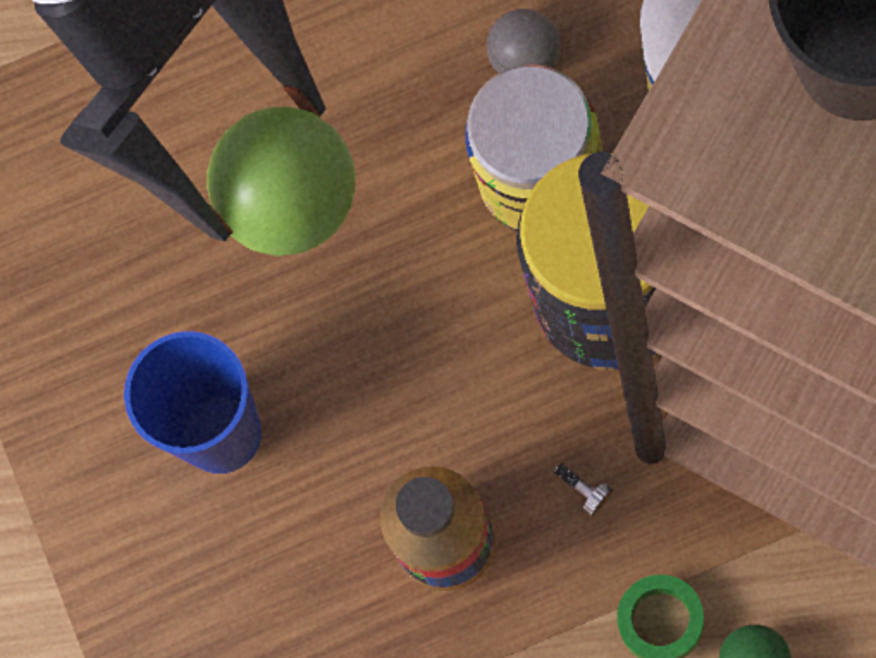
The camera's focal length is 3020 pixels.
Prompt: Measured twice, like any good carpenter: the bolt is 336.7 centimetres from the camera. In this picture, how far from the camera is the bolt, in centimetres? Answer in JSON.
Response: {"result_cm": 336.7}

